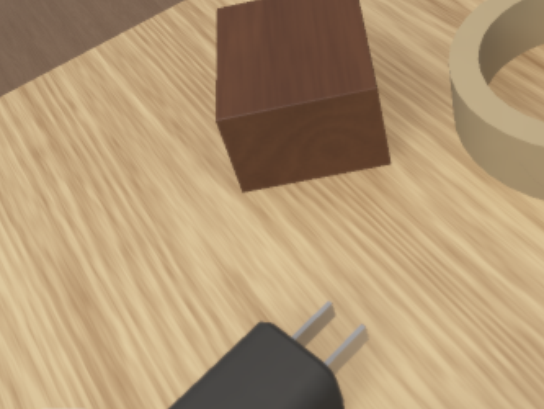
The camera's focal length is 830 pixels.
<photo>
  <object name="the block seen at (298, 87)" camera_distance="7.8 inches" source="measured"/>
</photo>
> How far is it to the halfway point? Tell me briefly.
Going by the figure you gave, it's 3.9 inches.
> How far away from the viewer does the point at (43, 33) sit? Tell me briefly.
The depth at the point at (43, 33) is 46.1 inches.
